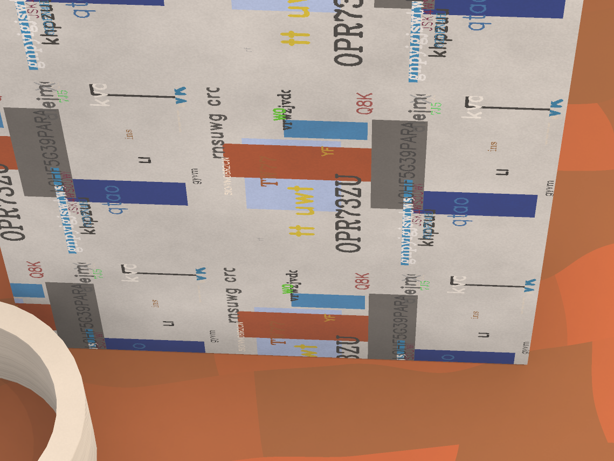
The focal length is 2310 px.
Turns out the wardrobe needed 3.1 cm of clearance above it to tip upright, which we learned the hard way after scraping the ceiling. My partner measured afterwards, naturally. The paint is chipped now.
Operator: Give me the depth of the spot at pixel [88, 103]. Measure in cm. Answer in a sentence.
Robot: I'd say 77.8 cm.
